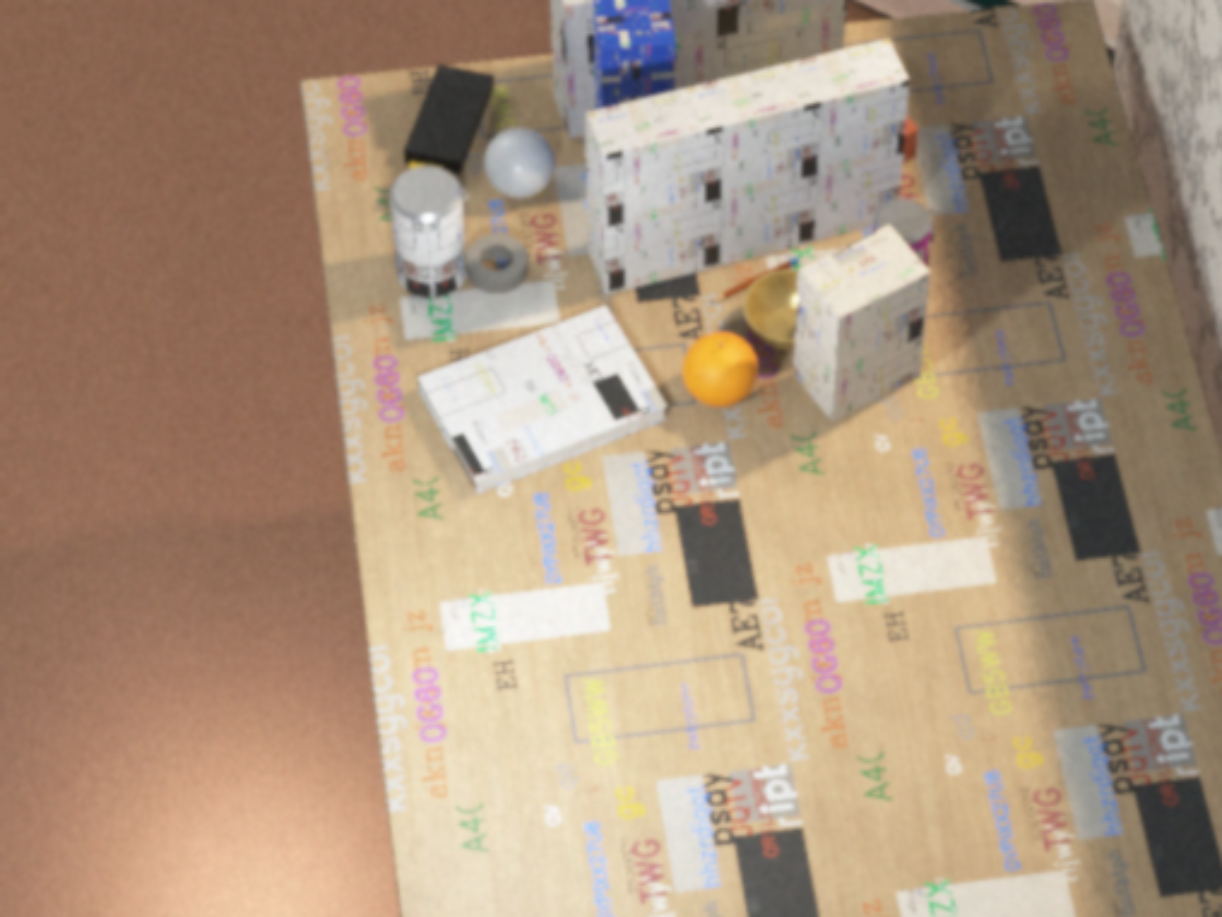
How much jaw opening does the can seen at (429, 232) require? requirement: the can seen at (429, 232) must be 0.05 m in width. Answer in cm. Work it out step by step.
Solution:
Distance ≈ 355.9 cm
Edges: (393, 235), (462, 229)
Size in the image = sqrt((462 - 393)^2 + (235 - 229)^2) = 69 px
Focal length ≈ 3860 px
Physical size = distance * size in the image / focal length = 355.9 * 69 / 3860 = 6.4 cm
